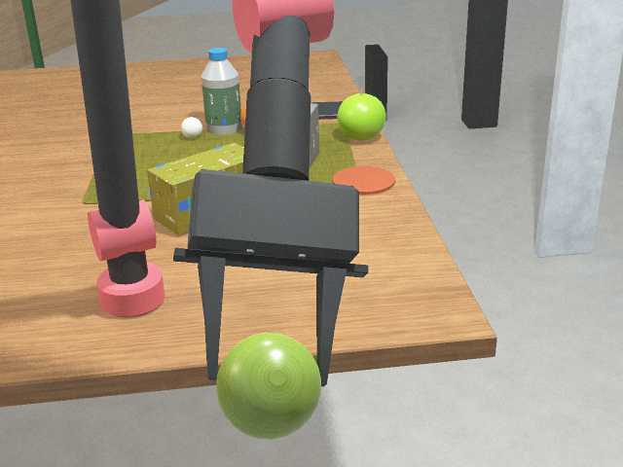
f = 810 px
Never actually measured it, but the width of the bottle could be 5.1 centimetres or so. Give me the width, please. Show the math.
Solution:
Distance: about 132.4 cm
Edges: (202, 92), (239, 89)
Apparent span = sqrt((239 - 202)^2 + (92 - 89)^2) = 37 px
Actual span = distance * apparent span / focal length = 132.4 * 37 / 810 = 6.0 cm
